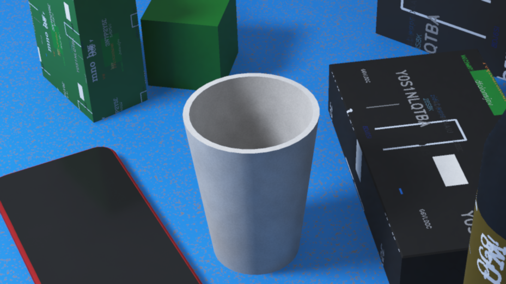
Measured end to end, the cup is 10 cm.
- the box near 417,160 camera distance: 54 cm
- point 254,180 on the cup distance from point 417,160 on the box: 11 cm
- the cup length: 10 cm
